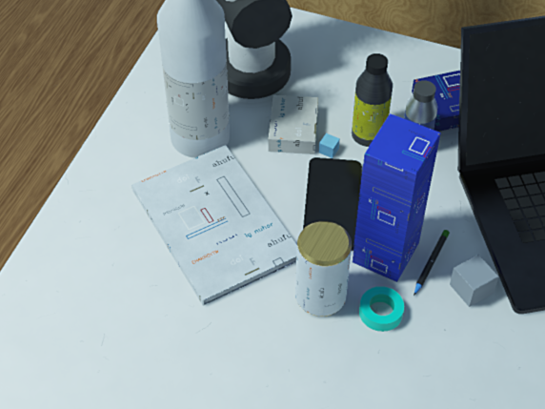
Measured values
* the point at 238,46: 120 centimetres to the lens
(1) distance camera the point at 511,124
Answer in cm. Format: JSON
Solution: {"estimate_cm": 113.7}
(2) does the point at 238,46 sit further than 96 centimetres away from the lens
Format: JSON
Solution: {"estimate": true}
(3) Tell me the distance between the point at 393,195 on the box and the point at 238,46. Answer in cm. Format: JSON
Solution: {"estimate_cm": 33.1}
